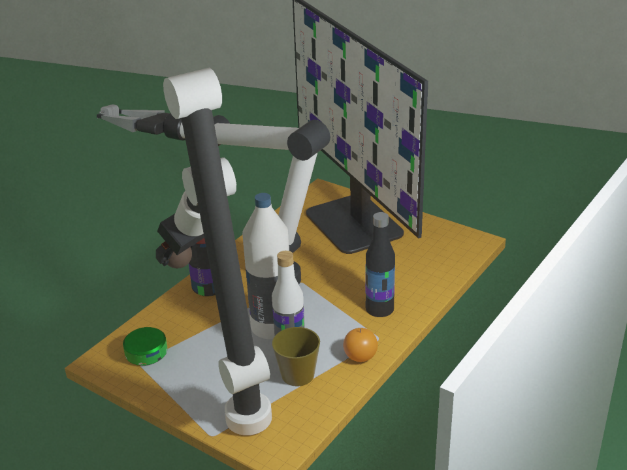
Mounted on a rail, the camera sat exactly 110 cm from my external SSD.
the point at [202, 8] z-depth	423 cm
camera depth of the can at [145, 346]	176 cm
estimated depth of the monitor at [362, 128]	197 cm
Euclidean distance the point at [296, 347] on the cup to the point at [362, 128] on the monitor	53 cm
